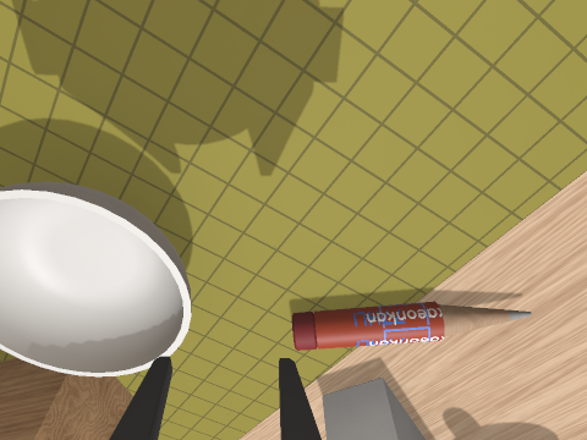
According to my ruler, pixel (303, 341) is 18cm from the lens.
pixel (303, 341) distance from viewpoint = 18cm.
